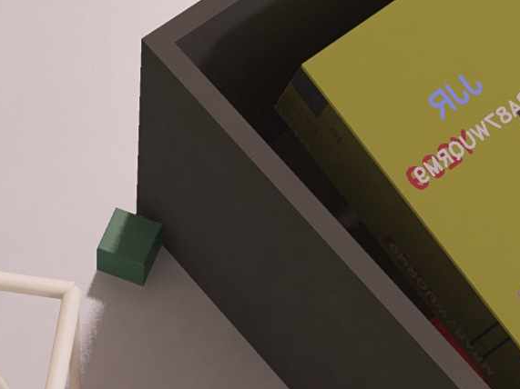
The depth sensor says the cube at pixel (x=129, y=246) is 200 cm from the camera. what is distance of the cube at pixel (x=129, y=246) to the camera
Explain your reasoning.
Depth = 200.0 cm (as stated)
So the depth is 200.0 cm.
